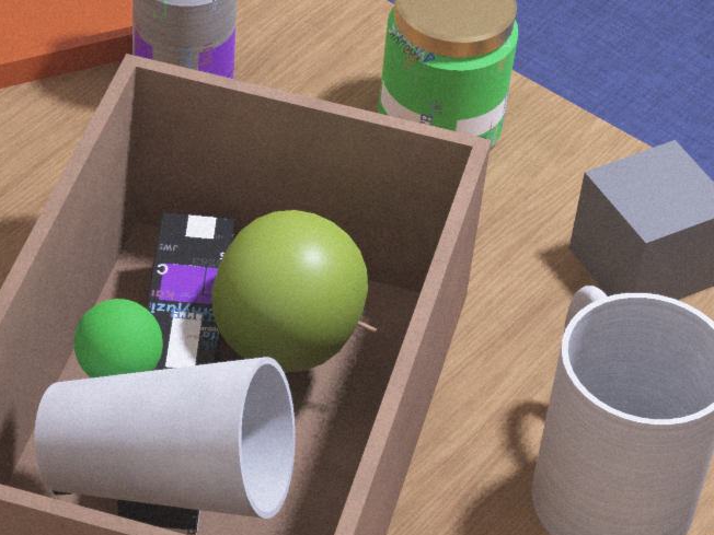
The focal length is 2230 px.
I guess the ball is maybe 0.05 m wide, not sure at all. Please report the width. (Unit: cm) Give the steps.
Depth ~ 106.8 cm
Edges: (73, 342), (160, 331)
Size in the image = sqrt((160 - 73)**2 + (342 - 331)**2) = 88 px
Physical size = depth * size in the image / focal length = 106.8 * 88 / 2230 = 4.2 cm
